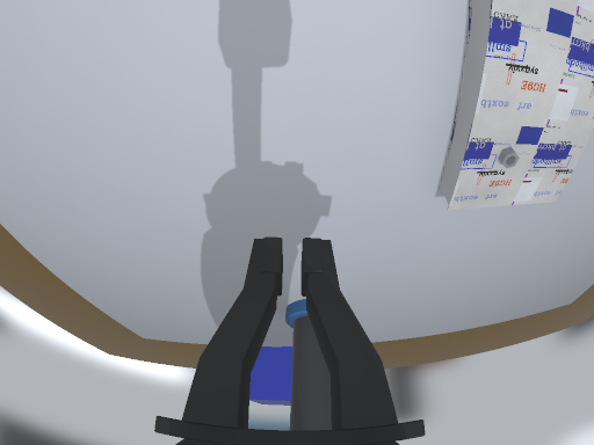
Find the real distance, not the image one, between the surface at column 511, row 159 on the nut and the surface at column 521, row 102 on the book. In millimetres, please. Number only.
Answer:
44
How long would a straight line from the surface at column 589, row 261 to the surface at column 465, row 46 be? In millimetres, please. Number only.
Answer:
497
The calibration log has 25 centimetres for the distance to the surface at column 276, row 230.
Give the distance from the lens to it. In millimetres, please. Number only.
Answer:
250
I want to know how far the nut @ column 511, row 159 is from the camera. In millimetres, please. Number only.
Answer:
149
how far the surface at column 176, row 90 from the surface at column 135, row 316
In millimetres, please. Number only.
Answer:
455
